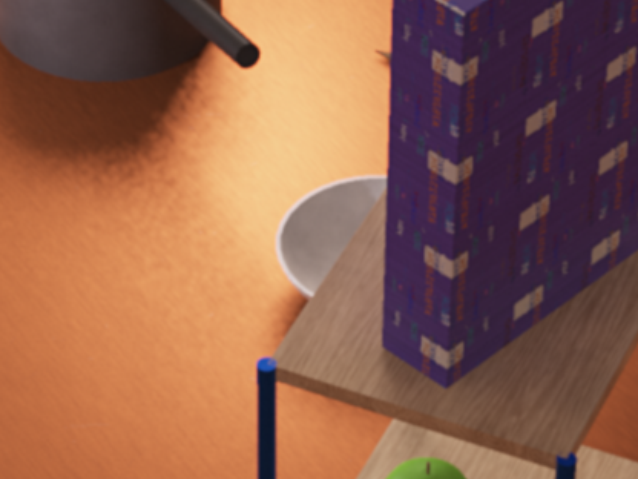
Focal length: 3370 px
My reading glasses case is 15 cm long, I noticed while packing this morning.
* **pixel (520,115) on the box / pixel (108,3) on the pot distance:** 75 cm
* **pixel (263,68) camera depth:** 278 cm
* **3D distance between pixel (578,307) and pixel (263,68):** 66 cm
